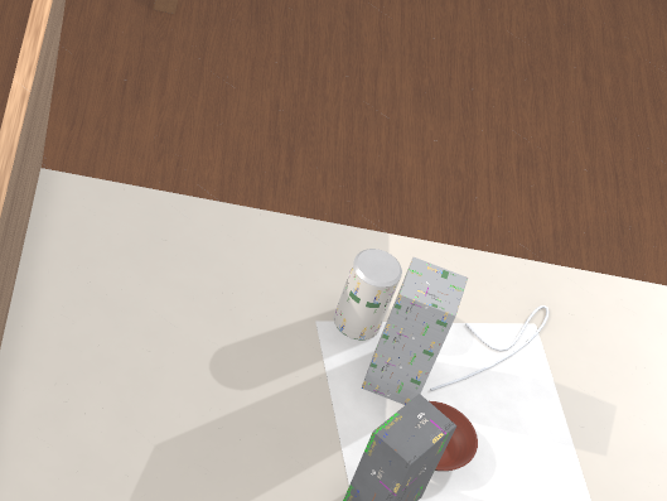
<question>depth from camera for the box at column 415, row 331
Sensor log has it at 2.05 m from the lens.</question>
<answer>2.05 m.</answer>
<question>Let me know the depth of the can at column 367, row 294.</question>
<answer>2.14 m.</answer>
